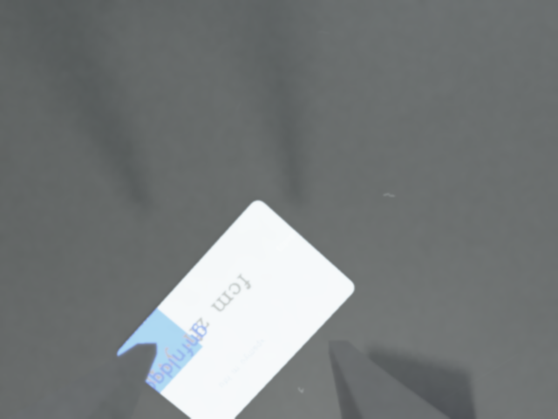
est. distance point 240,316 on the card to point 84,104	4 in.
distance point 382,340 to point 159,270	4 in.
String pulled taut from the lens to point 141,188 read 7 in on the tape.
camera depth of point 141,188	7 in.
